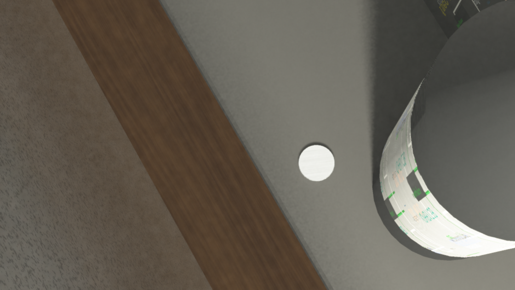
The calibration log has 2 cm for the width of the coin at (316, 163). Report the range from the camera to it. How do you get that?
Real size = 2.0 cm (your figure)
Edges: (298, 163), (334, 163)
Apparent size = 334 - 298 = 36 px
Focal length: about 870 px
Depth = focal length * real size / apparent size = 870 * 2.0 / 36 = 48.3 cm
